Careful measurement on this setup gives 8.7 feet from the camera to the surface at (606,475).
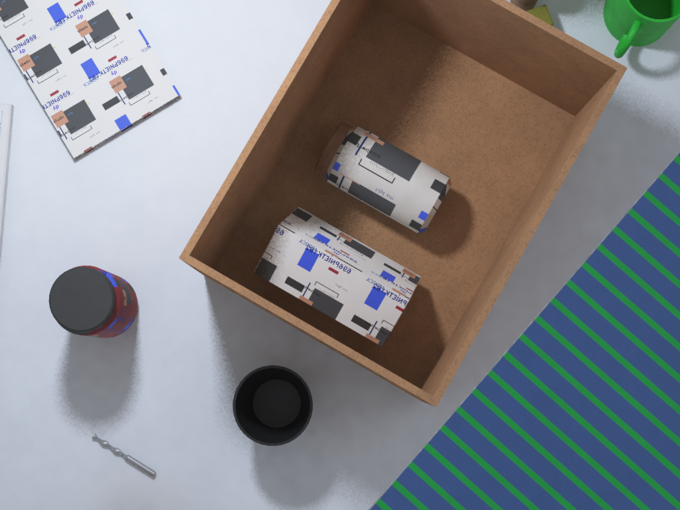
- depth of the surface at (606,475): 8.7 feet
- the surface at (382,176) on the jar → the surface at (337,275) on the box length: 0.5 feet
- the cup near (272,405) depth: 5.7 feet
